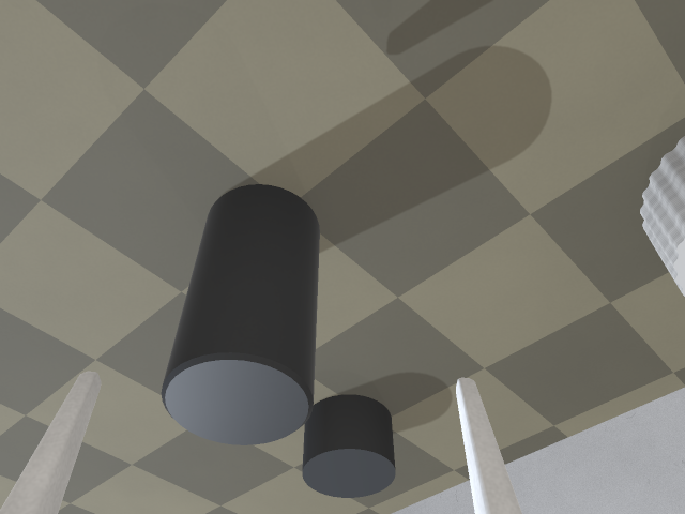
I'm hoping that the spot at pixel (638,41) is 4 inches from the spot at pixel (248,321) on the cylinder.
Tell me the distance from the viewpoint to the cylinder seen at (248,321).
Its depth is about 5.2 inches.
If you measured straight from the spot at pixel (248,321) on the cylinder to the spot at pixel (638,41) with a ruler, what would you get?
About 4.4 inches apart.
